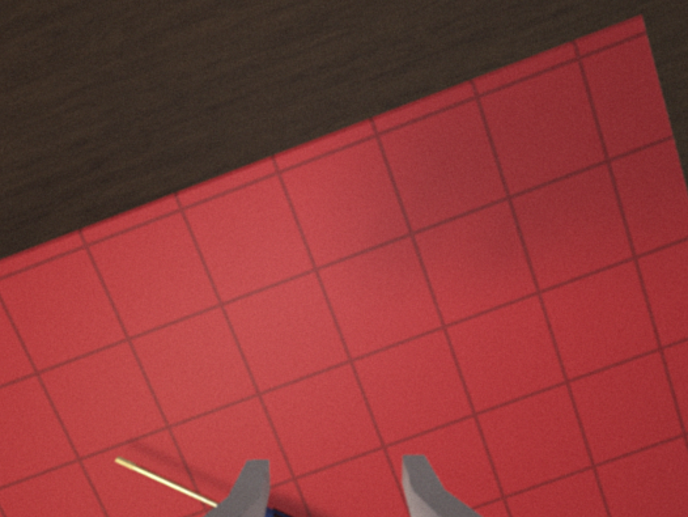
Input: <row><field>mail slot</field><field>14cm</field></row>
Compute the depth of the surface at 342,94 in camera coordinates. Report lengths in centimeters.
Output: about 94.4cm
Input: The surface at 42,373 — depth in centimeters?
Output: about 22.7cm
